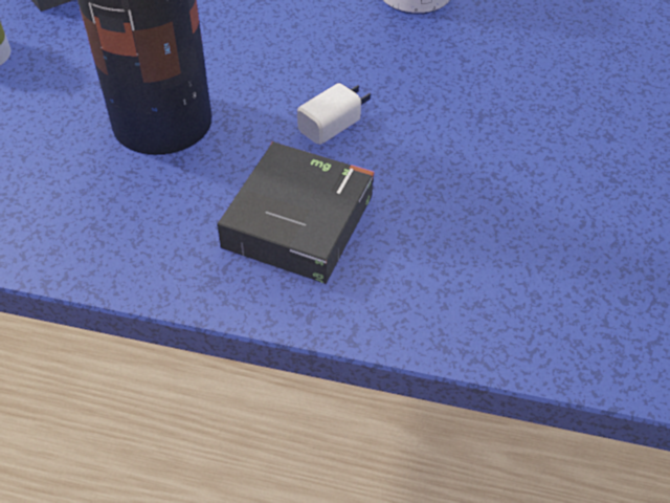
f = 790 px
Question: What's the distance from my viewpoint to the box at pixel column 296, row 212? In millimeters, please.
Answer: 514 millimetres

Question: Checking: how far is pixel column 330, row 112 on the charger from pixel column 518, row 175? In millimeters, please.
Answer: 145 millimetres

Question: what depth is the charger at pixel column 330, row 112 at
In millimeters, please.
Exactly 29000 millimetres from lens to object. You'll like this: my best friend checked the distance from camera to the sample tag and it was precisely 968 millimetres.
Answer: About 579 millimetres, going by the photo. Is 29000 millimetres a typo?

